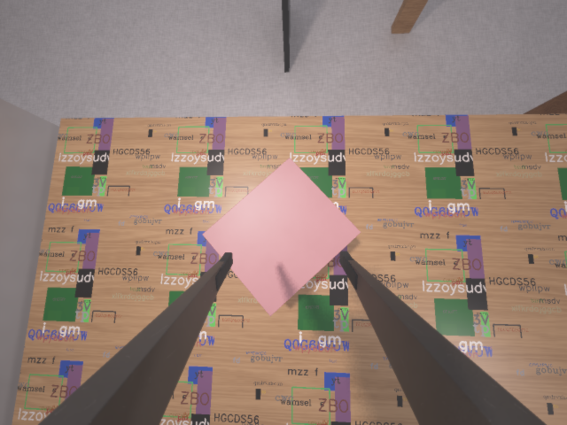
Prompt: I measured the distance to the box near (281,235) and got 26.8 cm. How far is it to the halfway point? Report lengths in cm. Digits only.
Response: 13.4

